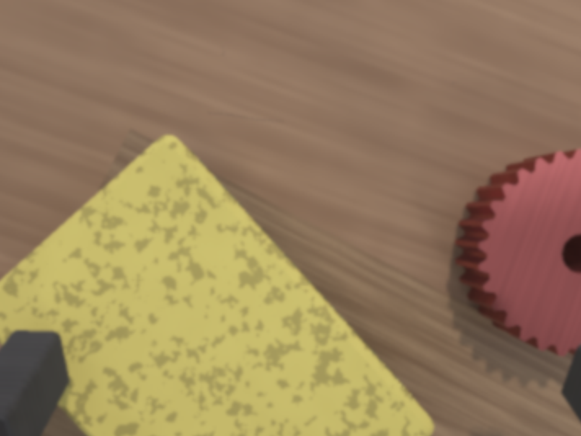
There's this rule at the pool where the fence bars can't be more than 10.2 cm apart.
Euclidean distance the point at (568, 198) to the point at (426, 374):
6.2 cm
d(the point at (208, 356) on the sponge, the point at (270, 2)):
9.9 cm
